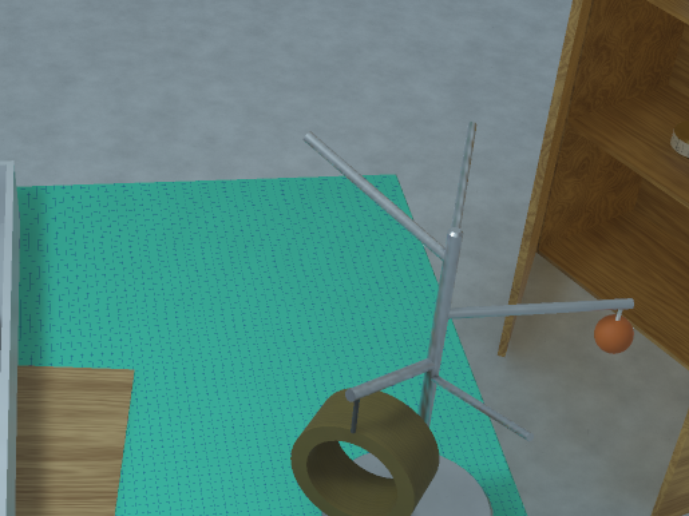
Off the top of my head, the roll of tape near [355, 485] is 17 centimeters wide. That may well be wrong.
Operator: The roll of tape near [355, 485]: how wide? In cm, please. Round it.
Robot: 10 centimeters
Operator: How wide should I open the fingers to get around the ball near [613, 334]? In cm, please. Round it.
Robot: 3 centimeters
